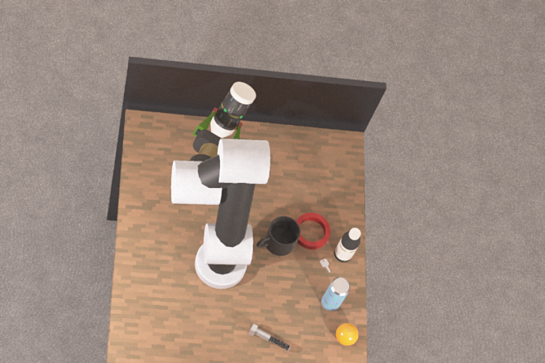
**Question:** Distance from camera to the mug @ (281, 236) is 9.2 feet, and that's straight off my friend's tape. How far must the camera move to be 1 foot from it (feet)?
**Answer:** 8.2

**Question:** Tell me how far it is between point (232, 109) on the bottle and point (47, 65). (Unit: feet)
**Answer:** 3.7

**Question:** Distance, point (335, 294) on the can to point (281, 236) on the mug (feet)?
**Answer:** 0.7

